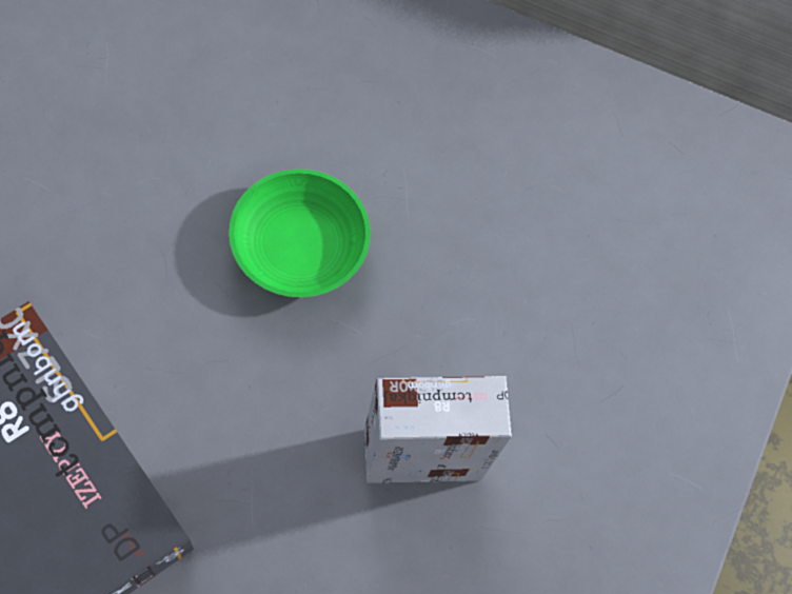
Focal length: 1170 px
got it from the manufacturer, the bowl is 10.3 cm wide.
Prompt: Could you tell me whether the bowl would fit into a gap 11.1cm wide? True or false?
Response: true

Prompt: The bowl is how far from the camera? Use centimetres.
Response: 89.1cm

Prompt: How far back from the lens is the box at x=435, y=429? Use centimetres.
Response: 72cm

